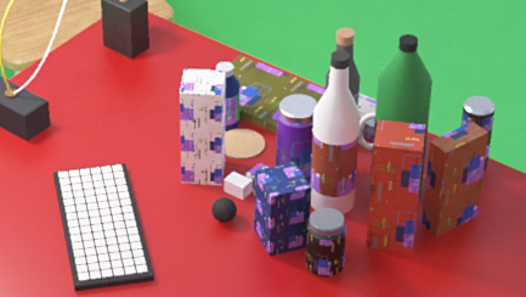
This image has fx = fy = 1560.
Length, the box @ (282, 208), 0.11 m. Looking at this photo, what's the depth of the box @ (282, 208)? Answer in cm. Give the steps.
Real span ≈ 11.0 cm (given)
Opposite edges: (282, 164), (282, 252)
Span in pixels = 252 − 164 = 88 px
Depth = focal length × real span / span in pixels = 1560 × 11.0 / 88 = 195.0 cm
